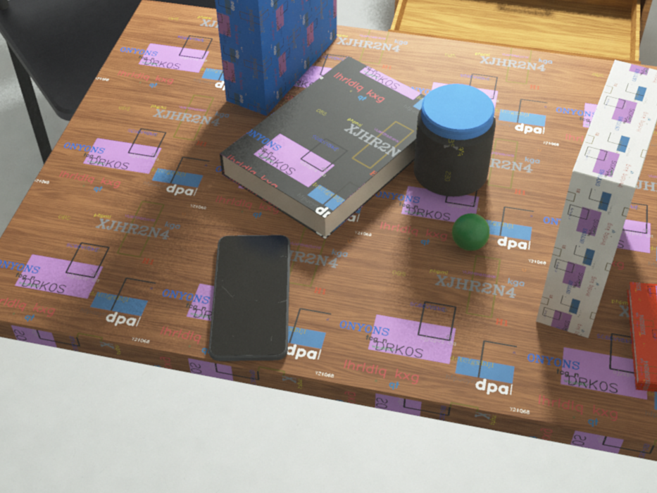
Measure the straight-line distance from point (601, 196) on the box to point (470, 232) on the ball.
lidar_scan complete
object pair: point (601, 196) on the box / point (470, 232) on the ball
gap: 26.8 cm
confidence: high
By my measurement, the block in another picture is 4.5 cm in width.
26.8 cm

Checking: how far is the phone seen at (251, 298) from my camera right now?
Around 132 cm

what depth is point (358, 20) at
Around 367.6 cm

